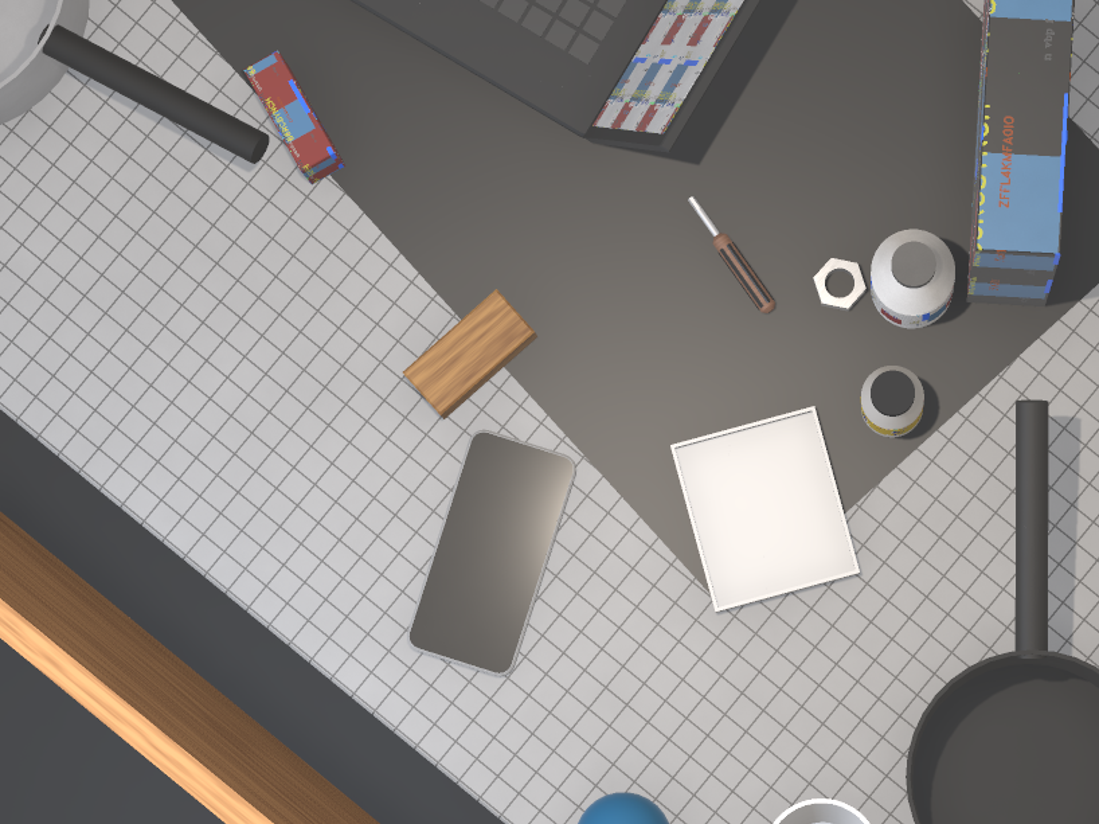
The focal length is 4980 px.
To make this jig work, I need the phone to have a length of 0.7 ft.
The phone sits 11.2 ft from the camera.
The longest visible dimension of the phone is 0.5 ft.
